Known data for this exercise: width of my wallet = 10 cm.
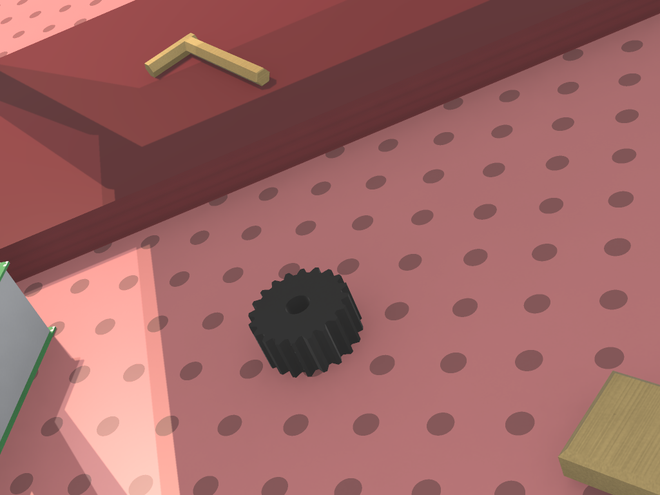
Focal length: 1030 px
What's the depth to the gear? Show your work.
Physical size ≈ 3.3 cm
Edge pixels: (260, 347), (352, 297)
Size in the image = √((352 − 260)² + (347 − 297)²) = 105 px
Depth = focal length × physical size / size in the image = 1030 × 3.3 / 105 = 32.4 cm
